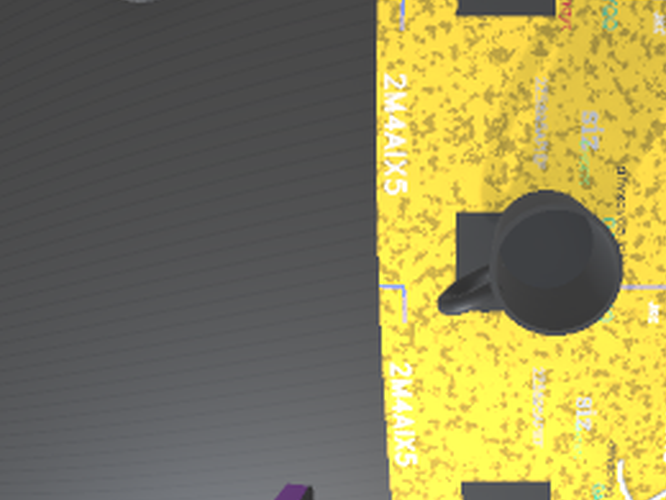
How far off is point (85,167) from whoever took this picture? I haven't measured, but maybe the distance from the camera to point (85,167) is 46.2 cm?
48.8 cm.
